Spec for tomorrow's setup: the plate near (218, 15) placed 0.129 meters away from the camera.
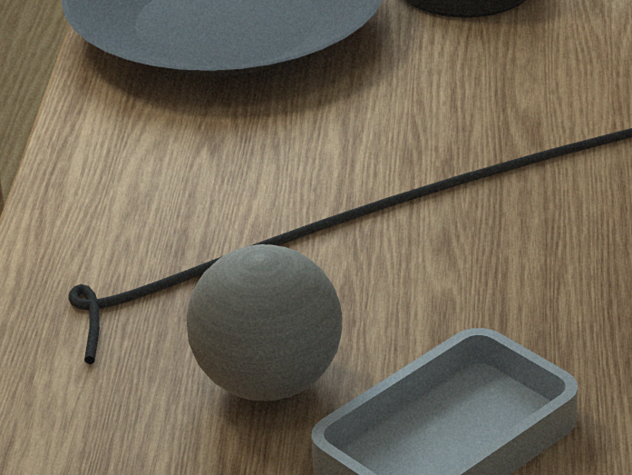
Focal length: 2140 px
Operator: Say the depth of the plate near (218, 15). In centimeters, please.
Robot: roughly 119.9 cm
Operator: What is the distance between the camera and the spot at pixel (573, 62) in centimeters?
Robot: roughly 115.1 cm
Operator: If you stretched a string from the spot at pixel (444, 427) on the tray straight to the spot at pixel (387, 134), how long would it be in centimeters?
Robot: roughly 23.8 cm
